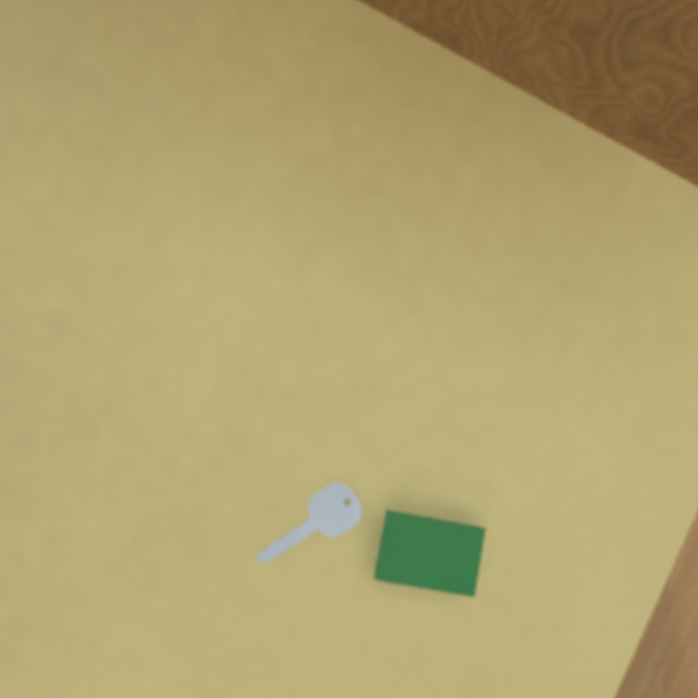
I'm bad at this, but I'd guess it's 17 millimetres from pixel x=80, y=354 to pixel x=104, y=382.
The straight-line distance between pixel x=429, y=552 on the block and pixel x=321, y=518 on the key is 56 millimetres.
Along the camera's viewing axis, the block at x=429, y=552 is 331 millimetres out.
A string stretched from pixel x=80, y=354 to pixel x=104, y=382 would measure 19 millimetres.
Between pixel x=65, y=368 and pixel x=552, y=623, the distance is 273 millimetres.
